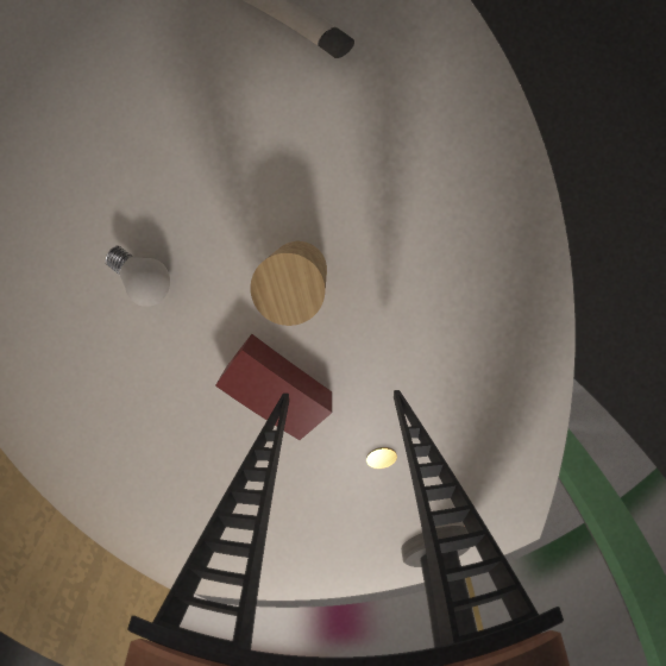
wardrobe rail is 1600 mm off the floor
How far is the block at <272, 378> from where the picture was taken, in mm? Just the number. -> 158
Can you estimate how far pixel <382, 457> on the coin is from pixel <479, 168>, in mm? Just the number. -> 207
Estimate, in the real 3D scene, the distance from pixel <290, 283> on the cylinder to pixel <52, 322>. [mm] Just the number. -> 223
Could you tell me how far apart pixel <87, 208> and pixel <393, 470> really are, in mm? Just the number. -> 300
